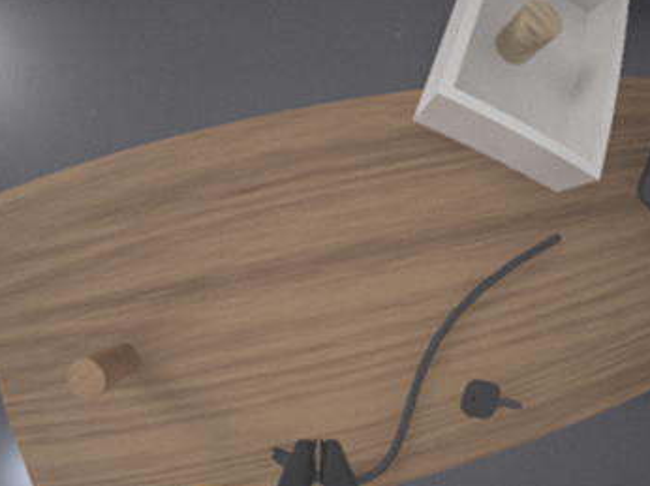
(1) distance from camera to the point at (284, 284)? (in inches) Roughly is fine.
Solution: It's 11 inches away.
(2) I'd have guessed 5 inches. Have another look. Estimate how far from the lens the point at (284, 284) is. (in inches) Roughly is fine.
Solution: That's 11 inches.
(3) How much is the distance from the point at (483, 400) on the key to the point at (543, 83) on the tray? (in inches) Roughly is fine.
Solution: The distance is about 9 inches.
